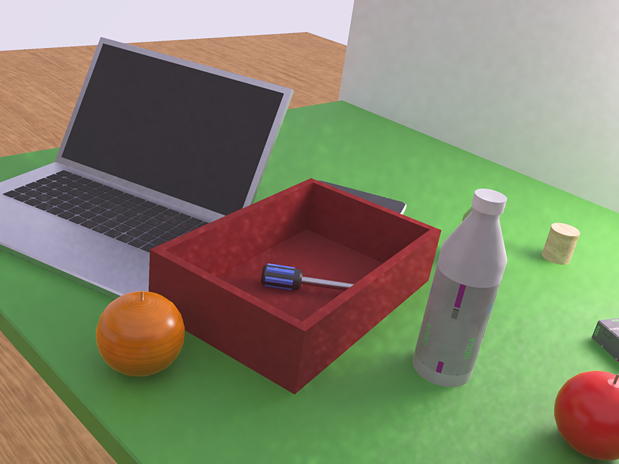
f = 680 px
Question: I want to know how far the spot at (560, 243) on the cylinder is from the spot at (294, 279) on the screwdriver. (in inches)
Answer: 16.2 inches

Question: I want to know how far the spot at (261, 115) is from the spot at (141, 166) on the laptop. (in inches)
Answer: 7.6 inches

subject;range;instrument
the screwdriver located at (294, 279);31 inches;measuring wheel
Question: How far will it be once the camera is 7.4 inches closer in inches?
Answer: 23.6 inches

